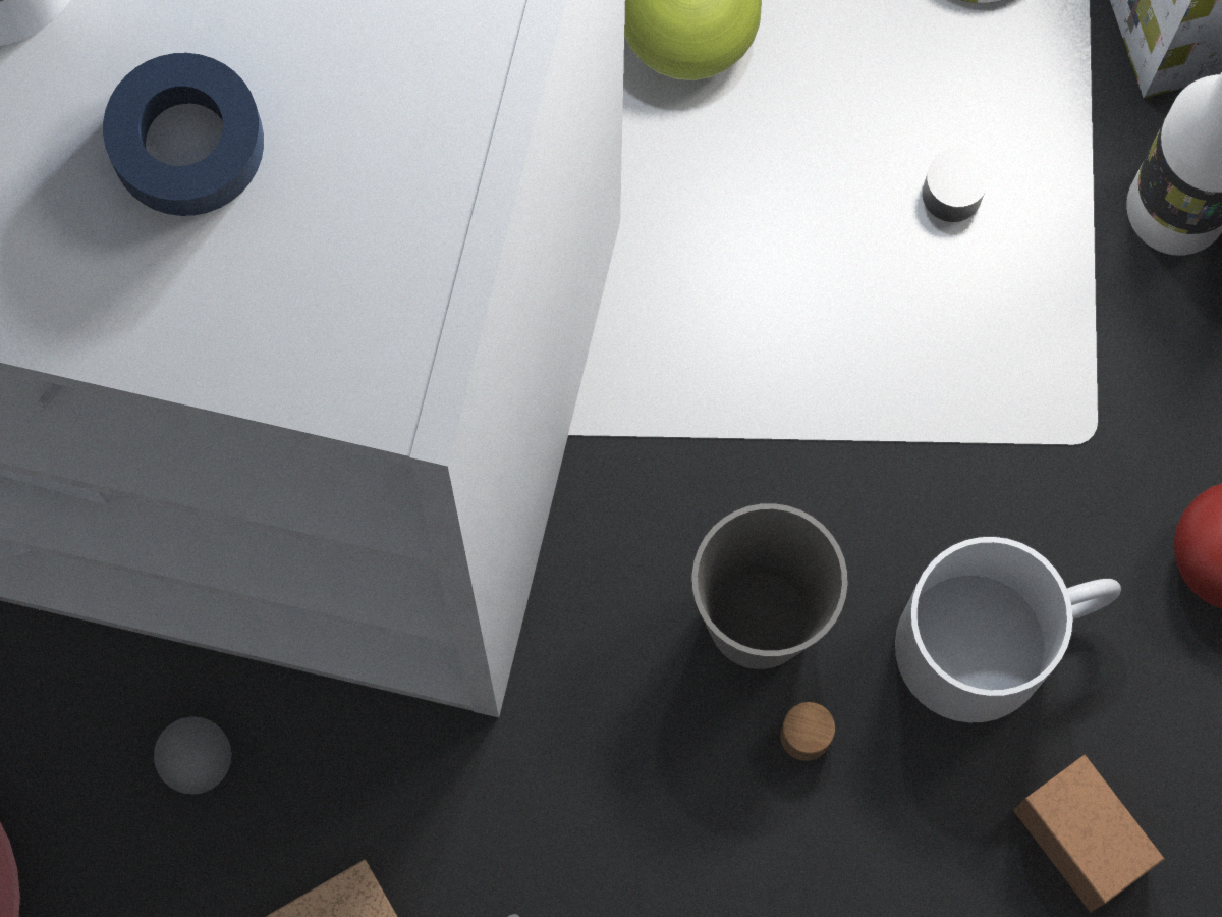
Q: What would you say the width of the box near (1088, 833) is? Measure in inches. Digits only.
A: 2.7
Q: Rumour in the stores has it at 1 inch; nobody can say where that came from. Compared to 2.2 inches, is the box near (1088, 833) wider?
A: Yep.
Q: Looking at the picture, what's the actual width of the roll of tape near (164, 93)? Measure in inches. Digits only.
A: 2.3
